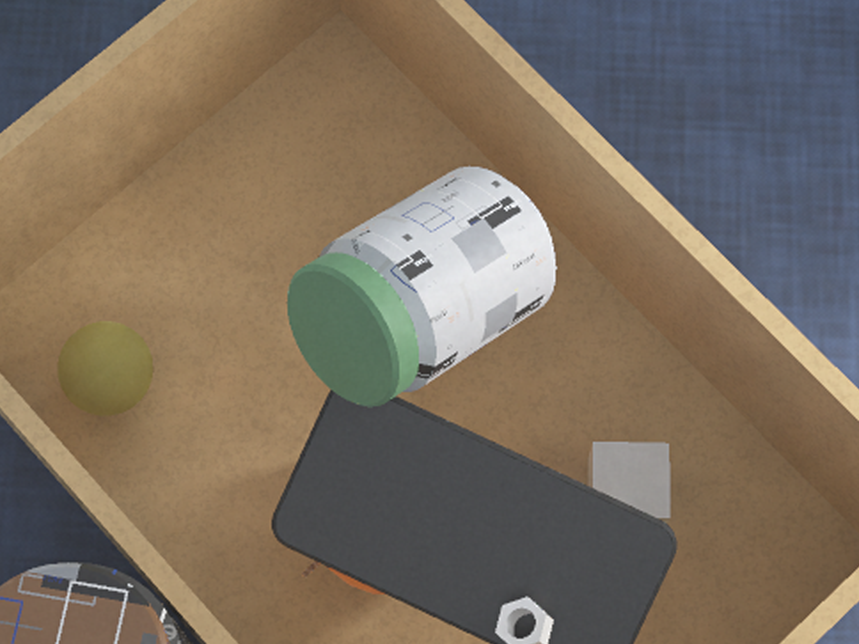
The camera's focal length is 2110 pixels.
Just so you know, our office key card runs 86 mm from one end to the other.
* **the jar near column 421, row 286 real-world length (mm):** 112
